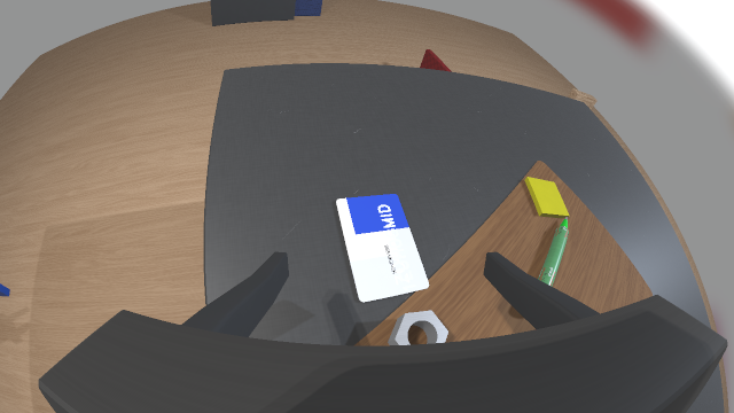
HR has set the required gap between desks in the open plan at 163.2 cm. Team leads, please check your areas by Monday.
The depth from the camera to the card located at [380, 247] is 20.8 cm.
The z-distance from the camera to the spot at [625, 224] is 30.7 cm.
